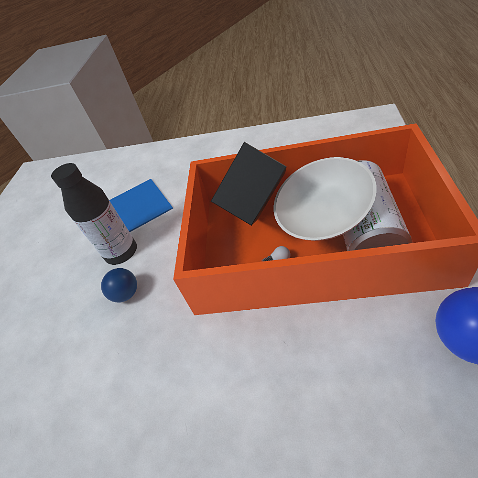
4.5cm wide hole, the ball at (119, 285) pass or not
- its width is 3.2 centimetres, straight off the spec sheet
Yep

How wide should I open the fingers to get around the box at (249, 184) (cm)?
4.2cm

